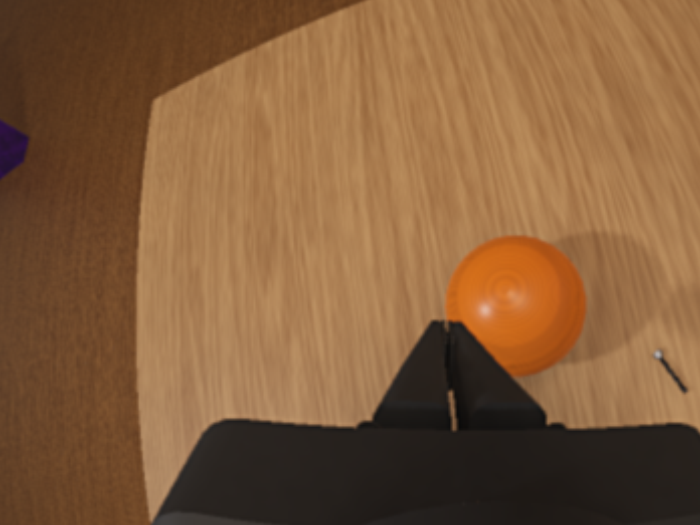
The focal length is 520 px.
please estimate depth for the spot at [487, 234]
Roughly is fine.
~24 cm
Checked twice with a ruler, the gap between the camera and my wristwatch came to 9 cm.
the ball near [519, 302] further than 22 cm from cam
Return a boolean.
false
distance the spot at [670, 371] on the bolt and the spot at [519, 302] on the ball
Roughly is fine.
~8 cm
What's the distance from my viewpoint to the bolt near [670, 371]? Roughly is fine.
~18 cm
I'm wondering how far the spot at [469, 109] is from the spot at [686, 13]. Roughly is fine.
~14 cm
